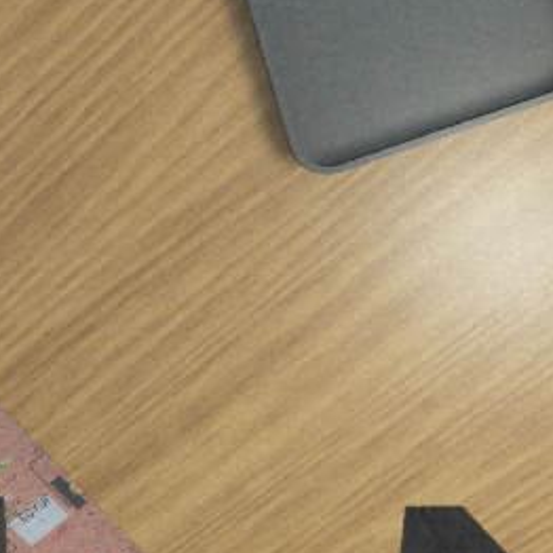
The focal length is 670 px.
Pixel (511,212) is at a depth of 0.435 m.
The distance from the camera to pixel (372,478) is 0.463 m.
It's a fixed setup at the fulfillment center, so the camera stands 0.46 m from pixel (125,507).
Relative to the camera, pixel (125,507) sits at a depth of 0.46 m.
